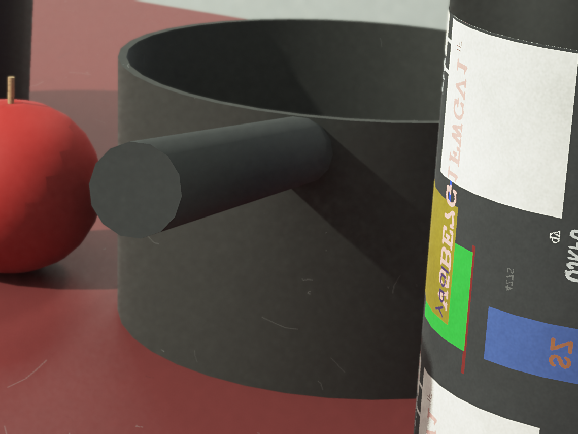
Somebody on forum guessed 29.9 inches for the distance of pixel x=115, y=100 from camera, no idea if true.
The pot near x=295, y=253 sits 22.7 inches from the camera.
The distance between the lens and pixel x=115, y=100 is 38.3 inches.
